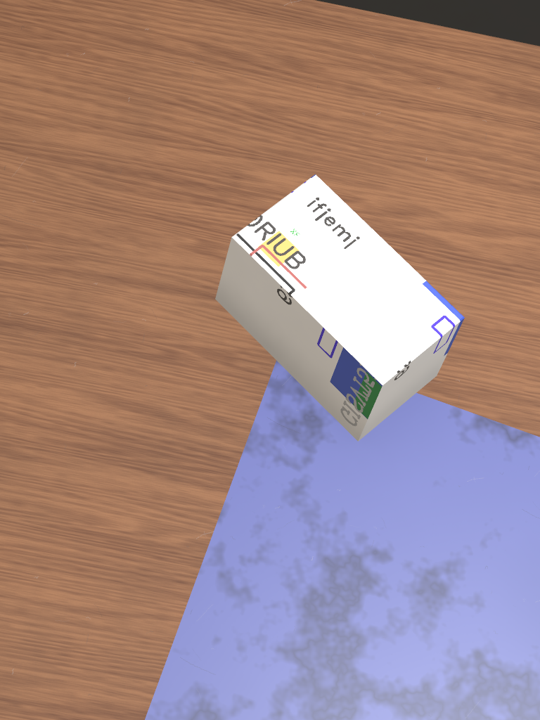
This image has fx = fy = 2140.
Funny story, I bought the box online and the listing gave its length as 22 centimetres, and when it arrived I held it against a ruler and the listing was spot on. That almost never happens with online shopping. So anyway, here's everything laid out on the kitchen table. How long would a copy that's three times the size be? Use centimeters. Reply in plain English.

That would be 66 cm.

